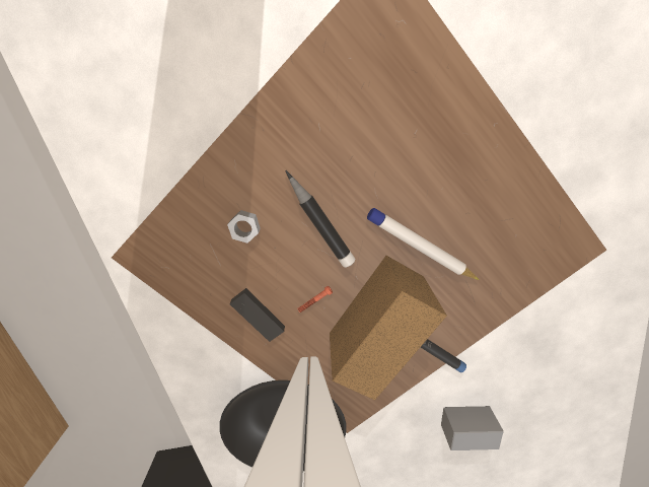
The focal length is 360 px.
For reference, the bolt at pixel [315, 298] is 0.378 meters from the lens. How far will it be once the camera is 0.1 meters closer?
0.278 meters

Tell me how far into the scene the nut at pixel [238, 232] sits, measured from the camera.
about 0.347 meters

